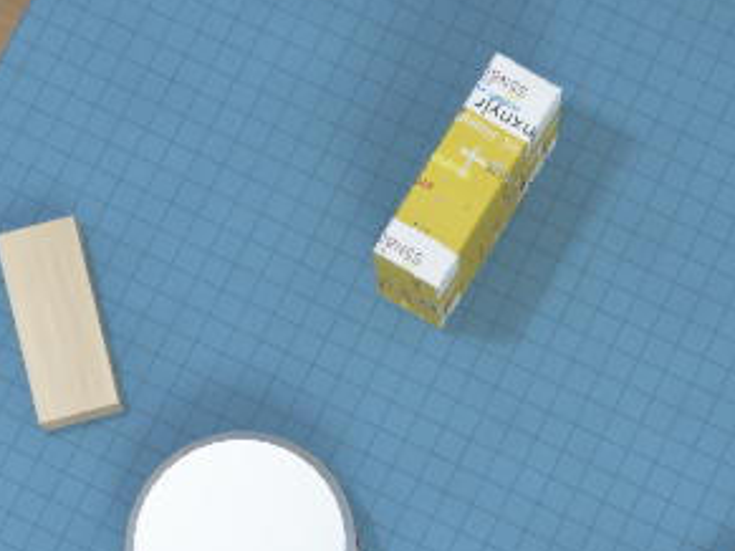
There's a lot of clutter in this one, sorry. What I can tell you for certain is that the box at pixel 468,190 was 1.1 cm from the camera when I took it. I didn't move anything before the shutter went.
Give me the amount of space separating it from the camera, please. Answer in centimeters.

That 1.1 cm doesn't fit this picture. I'd estimate 95.1 cm.

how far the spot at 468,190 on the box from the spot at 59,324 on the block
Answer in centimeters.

approx. 17.1 cm

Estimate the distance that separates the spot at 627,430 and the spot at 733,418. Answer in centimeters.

approx. 4.1 cm

